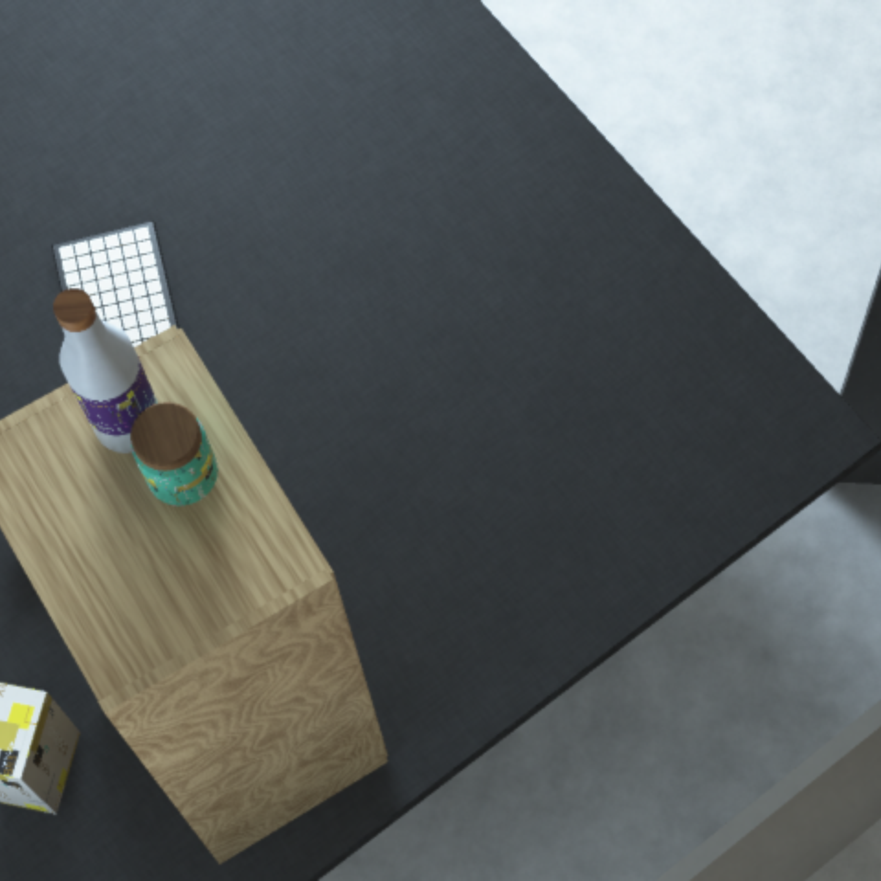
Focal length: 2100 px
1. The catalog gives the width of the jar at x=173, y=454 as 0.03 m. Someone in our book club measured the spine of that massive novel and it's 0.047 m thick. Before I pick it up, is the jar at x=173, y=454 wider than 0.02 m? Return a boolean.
True
